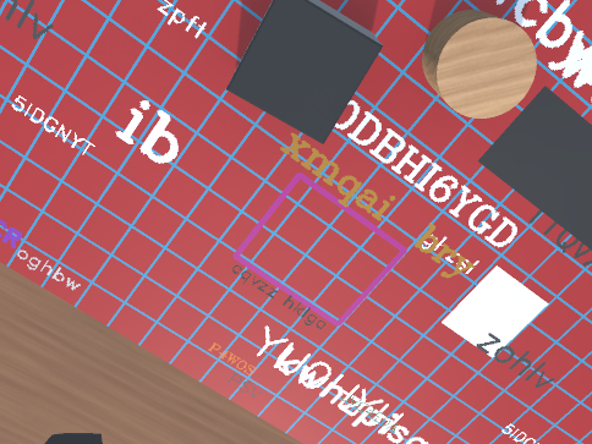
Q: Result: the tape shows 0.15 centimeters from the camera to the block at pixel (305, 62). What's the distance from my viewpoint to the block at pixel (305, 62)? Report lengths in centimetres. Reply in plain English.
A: That 0.15 centimeters doesn't fit this picture. I'd estimate 17.6 centimeters.
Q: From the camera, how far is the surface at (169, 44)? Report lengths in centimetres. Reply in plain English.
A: Maybe 20.4 centimeters.
